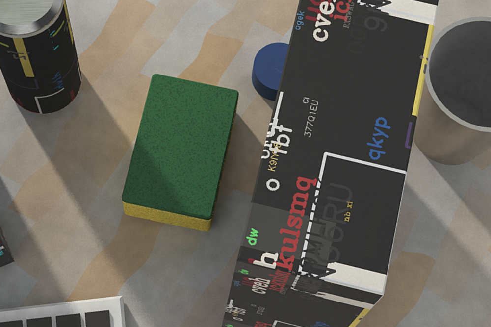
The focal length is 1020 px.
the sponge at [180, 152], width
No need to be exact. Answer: 6 centimeters
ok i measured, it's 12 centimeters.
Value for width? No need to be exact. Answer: 12 centimeters
